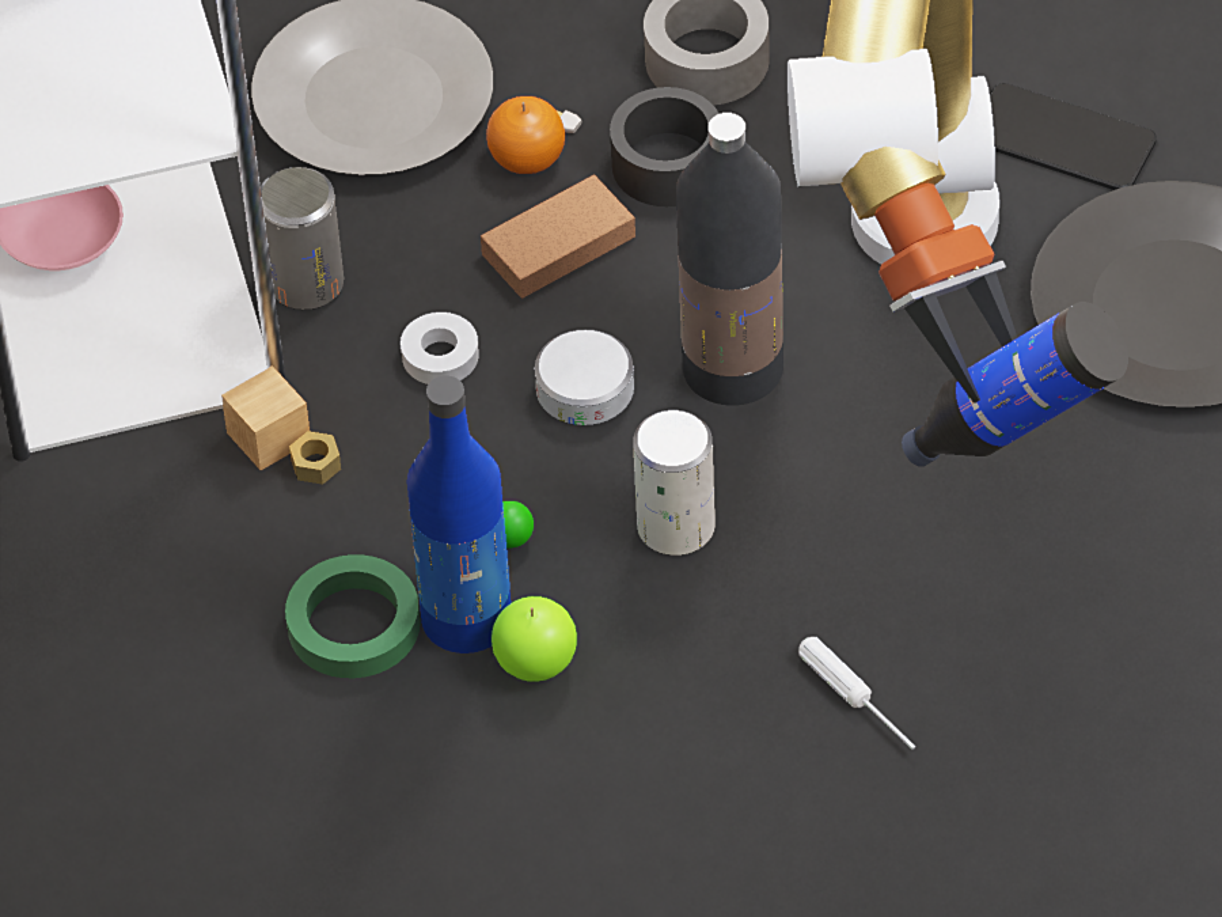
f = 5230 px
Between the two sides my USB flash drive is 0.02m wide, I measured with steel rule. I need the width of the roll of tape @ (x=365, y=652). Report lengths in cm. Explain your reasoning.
Distance from the camera ≈ 435.7 cm
Endpoints: (287, 624), (419, 608)
Apparent span = √((419 - 287)² + (624 - 608)²) = 133 px
True span = distance from the camera × apparent span / focal length = 435.7 × 133 / 5230 = 11.1 cm
